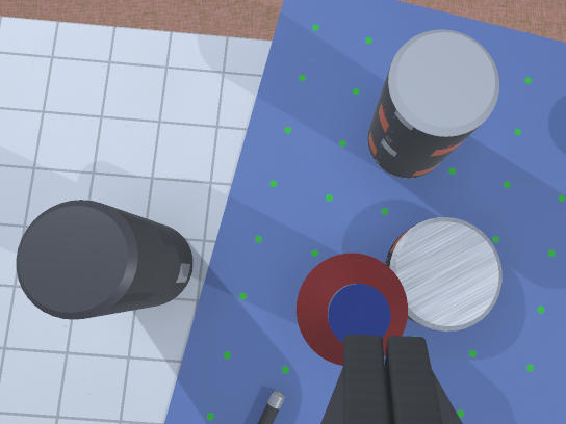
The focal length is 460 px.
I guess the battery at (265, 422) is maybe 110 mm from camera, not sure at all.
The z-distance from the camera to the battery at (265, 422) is 349 mm.
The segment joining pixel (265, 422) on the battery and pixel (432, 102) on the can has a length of 258 mm.
